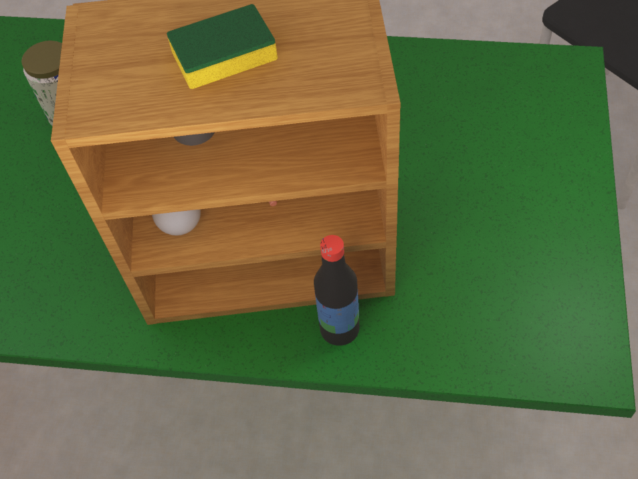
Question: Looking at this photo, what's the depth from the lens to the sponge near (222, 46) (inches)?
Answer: 35.7 in

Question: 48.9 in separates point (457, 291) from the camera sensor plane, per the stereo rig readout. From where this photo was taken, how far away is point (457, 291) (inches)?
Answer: 48.9 in

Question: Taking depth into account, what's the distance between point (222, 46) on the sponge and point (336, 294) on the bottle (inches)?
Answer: 14.3 in

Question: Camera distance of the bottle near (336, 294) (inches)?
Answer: 42.6 in

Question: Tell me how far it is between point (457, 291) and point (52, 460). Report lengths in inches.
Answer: 49 in

